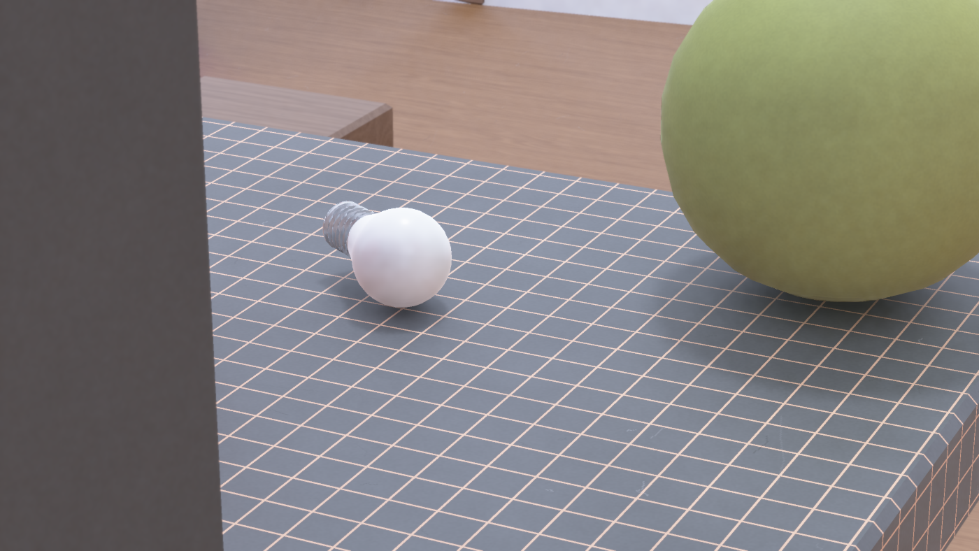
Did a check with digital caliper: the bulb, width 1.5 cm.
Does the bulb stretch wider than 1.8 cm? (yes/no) No.
